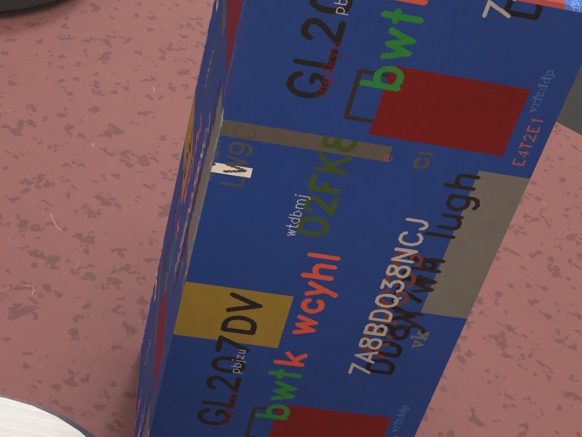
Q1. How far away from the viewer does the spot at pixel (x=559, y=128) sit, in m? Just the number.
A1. 0.581

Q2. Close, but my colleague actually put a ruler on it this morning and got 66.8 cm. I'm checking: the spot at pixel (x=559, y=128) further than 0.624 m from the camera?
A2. Yes.

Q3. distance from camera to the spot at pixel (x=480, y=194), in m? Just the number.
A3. 0.316

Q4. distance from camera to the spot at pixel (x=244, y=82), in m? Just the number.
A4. 0.291

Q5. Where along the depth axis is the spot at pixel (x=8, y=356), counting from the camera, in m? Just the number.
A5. 0.464

